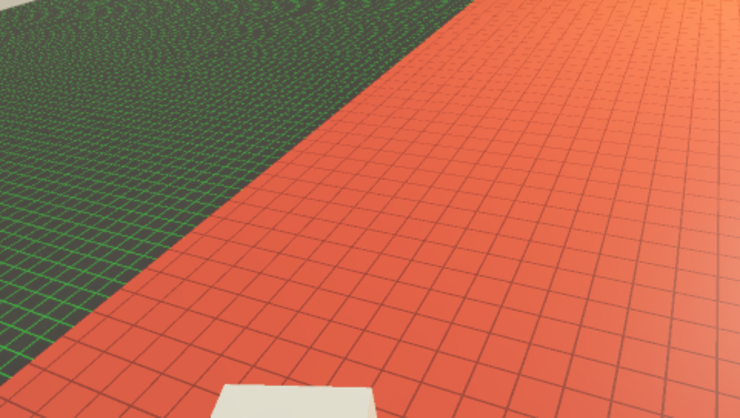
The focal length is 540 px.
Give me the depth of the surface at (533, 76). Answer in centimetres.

Around 47.2 cm.

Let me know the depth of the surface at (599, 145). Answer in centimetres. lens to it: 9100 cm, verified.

That 9100 cm doesn't fit this picture. I'd estimate 35.9 cm.

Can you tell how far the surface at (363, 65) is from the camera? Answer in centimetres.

Around 252.2 cm.

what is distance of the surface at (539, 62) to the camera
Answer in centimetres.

Around 49.8 cm.

